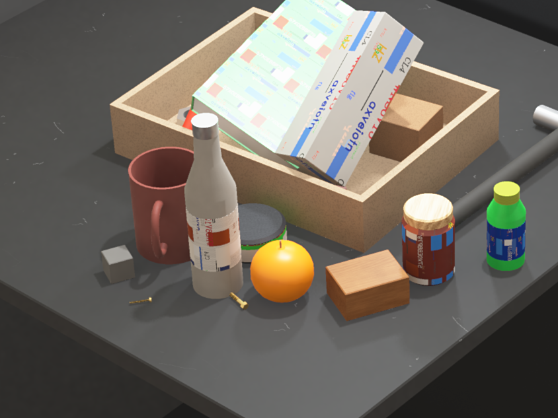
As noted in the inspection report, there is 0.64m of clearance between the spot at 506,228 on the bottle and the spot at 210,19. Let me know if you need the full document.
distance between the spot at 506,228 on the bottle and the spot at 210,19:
0.64m.
